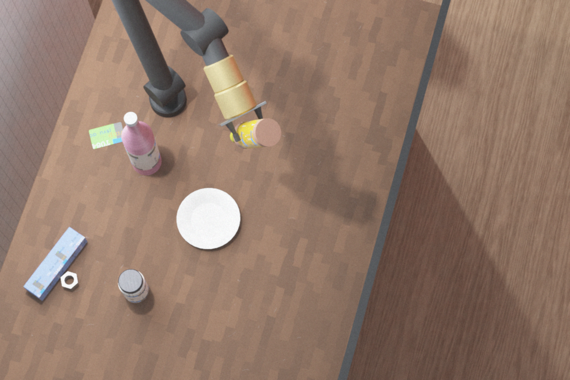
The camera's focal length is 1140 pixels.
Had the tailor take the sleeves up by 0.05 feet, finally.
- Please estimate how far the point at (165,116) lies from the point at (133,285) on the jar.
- 1.6 feet
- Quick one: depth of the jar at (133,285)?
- 8.9 feet
